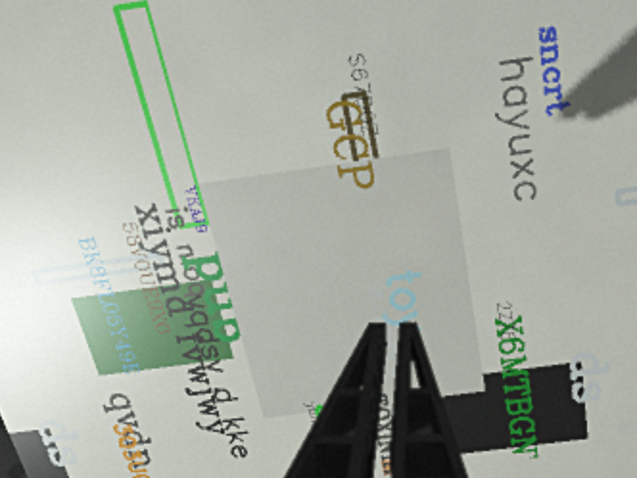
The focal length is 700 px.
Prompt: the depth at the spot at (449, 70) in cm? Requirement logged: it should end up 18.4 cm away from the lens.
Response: 20.1

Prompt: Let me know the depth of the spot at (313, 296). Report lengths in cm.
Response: 23.8

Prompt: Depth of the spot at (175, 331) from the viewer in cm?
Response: 25.1

